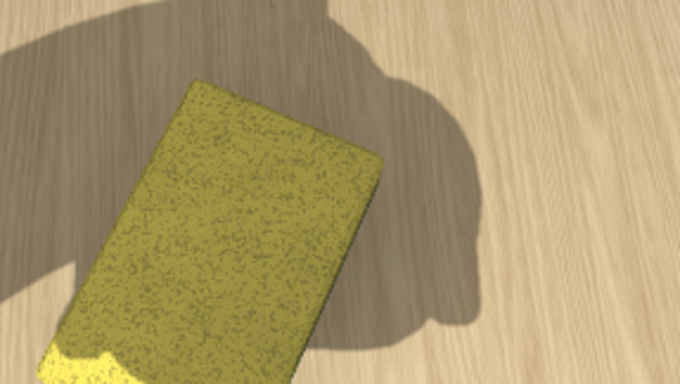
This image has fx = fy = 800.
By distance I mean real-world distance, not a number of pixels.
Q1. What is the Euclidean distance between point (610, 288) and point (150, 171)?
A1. Close to 162 mm.

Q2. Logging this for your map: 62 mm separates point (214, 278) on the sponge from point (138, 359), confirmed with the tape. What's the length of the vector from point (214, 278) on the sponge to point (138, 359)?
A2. Using the given value, 62 mm.

